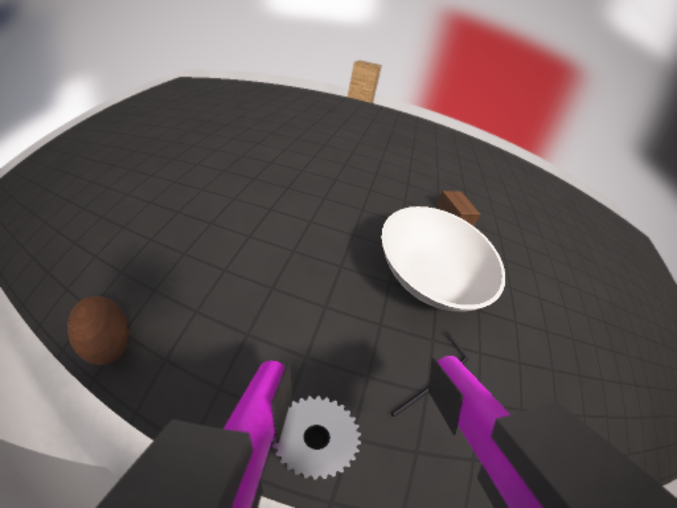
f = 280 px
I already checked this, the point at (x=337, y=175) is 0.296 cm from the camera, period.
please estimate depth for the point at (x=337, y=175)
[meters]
That 0.296 cm doesn't fit this picture. I'd estimate 0.296 metres.

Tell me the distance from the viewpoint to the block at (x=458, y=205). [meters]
0.261 metres

